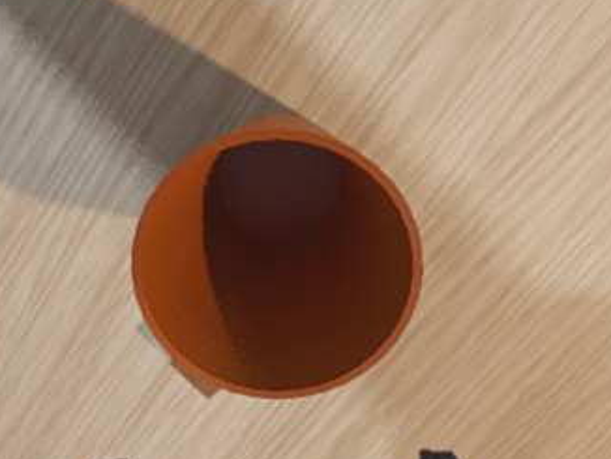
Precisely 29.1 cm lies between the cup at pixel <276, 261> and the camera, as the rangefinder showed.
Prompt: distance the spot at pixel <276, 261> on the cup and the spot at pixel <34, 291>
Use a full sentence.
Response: The straight-line distance between the spot at pixel <276, 261> on the cup and the spot at pixel <34, 291> is 12.6 cm.

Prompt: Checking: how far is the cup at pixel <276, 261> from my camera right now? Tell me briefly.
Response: The cup at pixel <276, 261> sits 29.1 cm from the camera.

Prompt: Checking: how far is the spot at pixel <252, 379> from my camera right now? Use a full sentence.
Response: Measured from the camera, the spot at pixel <252, 379> is 21.5 cm away.

